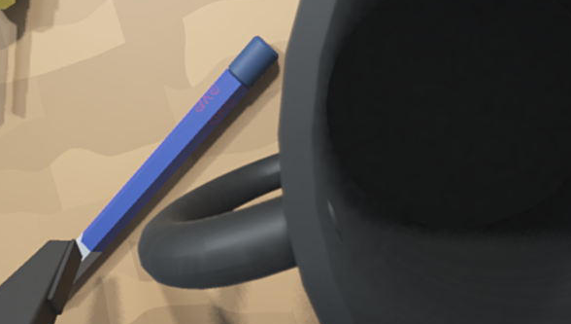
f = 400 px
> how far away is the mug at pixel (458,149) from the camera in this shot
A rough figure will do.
0.13 m
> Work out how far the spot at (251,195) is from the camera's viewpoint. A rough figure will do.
0.11 m
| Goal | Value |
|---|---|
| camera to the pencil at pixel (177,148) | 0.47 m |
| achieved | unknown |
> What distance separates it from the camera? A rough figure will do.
0.13 m
